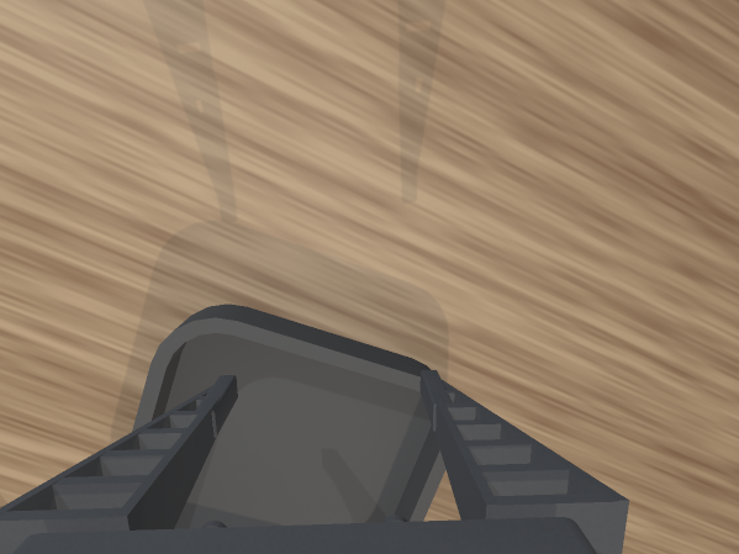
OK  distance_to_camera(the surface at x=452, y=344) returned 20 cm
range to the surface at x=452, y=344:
20 cm
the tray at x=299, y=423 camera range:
19.8 cm
